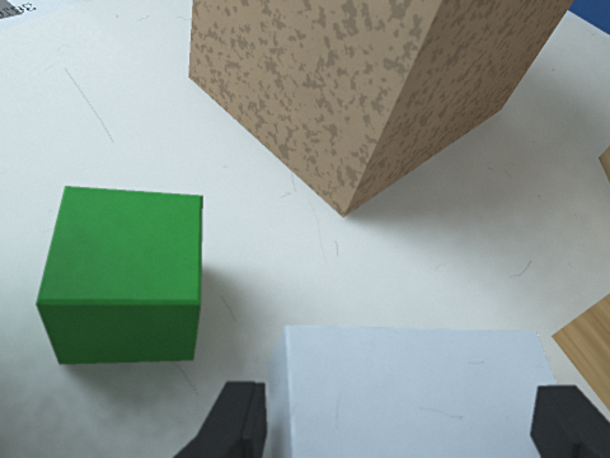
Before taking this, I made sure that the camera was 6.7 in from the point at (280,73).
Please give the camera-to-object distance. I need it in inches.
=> 6.7
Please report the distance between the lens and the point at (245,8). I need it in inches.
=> 6.6
